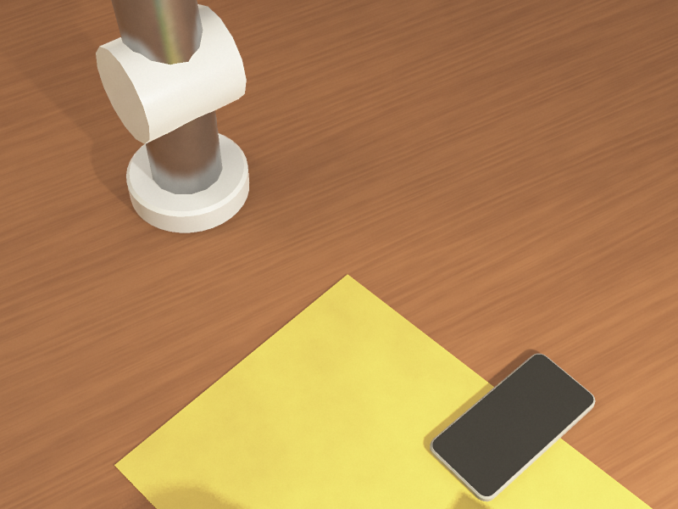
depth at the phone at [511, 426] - 92.3 cm.
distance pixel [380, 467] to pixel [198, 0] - 73.3 cm.
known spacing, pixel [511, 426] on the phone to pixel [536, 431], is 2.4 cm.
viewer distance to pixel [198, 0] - 134.7 cm.
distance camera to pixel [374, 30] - 131 cm.
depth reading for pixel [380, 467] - 90.9 cm.
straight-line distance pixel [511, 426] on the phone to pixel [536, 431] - 2.4 cm.
